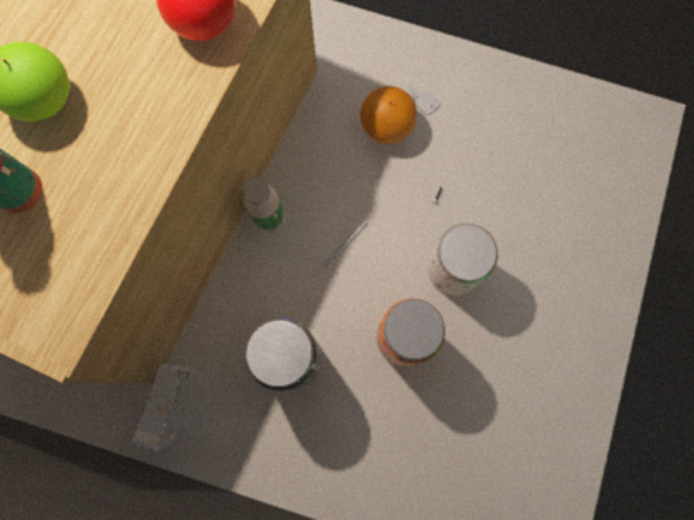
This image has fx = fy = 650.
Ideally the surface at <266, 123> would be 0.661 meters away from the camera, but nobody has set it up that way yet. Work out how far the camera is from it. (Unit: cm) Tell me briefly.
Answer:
Depth: 80.6 cm.
